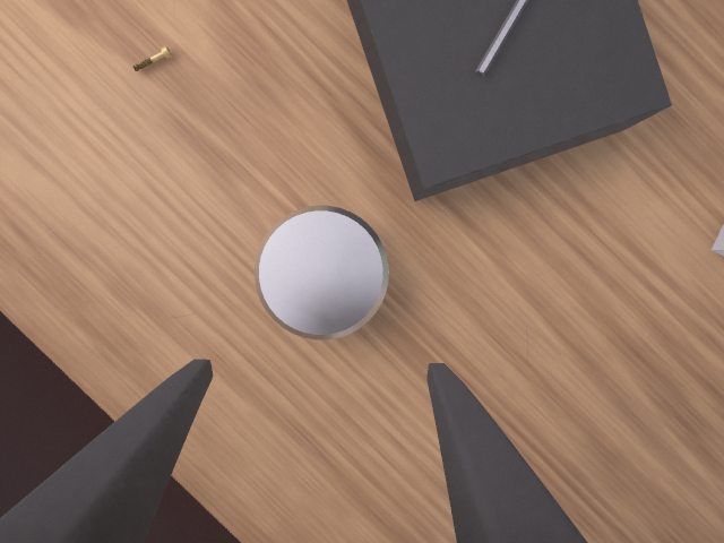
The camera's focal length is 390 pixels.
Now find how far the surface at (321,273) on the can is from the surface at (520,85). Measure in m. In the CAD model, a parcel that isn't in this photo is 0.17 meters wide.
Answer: Approximately 0.163 meters.
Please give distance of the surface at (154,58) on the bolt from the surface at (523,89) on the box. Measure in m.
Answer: Approximately 0.245 meters.
